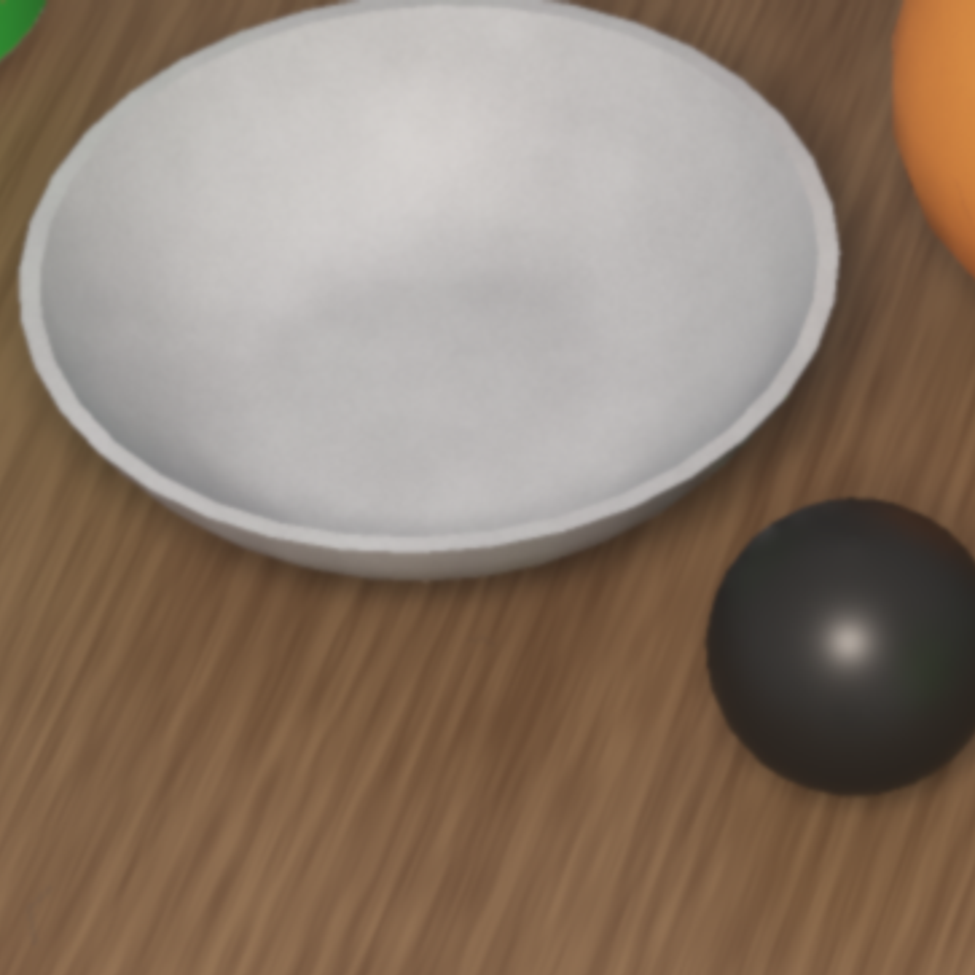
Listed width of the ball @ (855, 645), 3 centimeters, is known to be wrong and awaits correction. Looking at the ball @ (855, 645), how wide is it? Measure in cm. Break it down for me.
Depth: about 98.1 cm
Opposite edges: (749, 752), (958, 543)
Size in the image = sqrt((958 - 749)^2 + (752 - 543)^2) = 296 px
Focal length: about 6910 px
True size = depth * size in the image / focal length = 98.1 * 296 / 6910 = 4.2 cm
